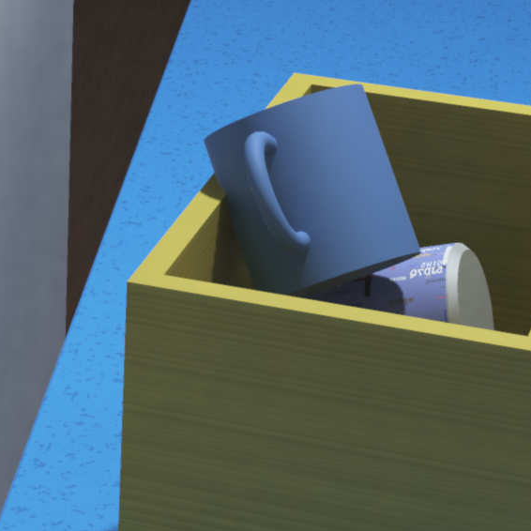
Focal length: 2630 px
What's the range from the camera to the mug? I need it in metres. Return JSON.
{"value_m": 1.3}
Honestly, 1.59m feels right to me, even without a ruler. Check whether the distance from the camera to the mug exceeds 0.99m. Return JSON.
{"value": true}
